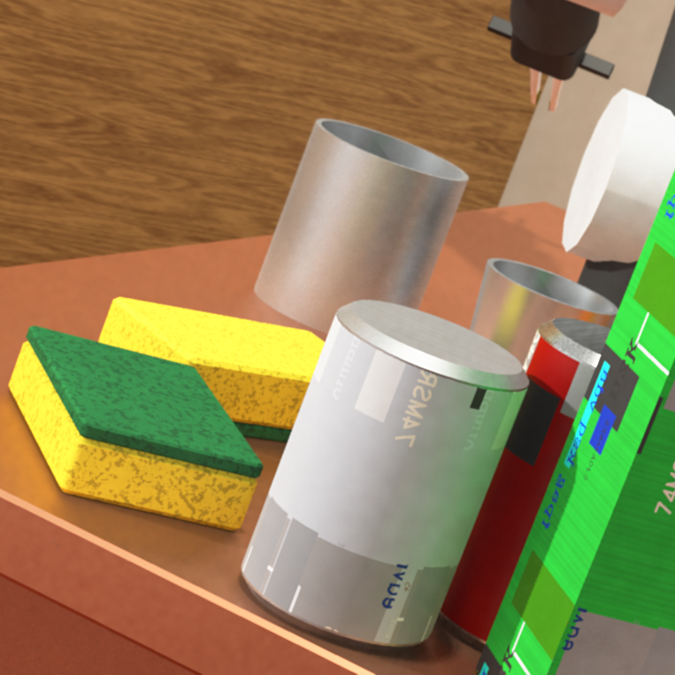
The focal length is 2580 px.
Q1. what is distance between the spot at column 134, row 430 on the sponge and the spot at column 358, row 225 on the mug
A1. 39.1cm

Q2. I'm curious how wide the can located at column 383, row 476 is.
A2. 7.3cm

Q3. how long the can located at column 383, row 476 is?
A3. 12.5cm

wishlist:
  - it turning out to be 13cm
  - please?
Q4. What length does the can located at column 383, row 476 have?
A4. 12.5cm

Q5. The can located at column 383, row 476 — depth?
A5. 90.3cm

